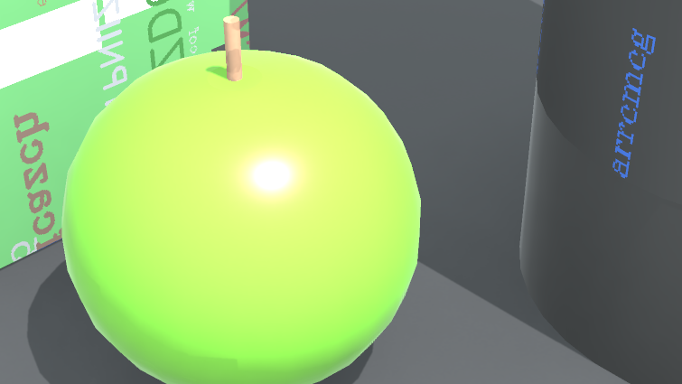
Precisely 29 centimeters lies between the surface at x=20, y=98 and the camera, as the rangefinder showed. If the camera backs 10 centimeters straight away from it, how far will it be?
Going by the figure you gave, it's 39 centimeters.
